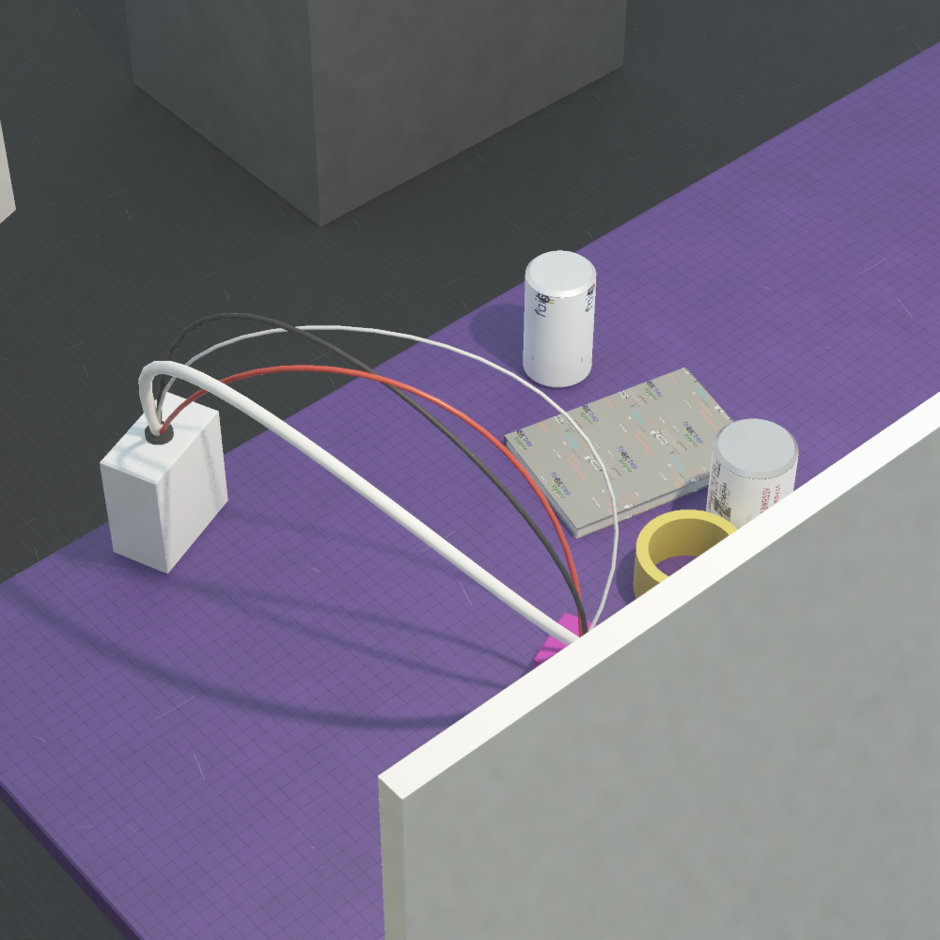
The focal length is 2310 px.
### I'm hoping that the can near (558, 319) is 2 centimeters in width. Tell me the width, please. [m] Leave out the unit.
0.06

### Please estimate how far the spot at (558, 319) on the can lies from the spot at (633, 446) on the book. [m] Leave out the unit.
0.14

